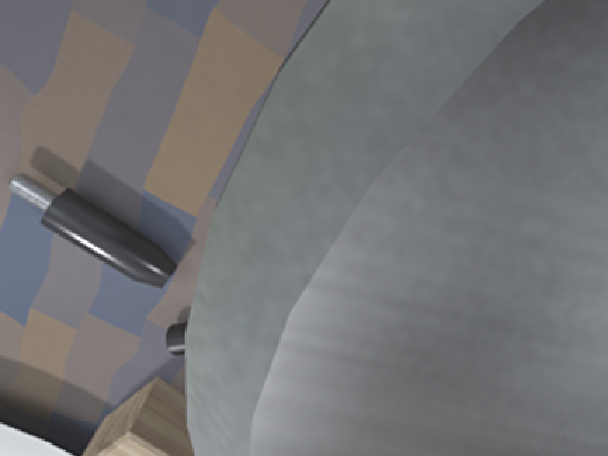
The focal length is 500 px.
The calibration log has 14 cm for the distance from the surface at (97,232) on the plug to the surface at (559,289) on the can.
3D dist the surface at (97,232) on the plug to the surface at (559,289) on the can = 14 cm
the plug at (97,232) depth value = 14 cm
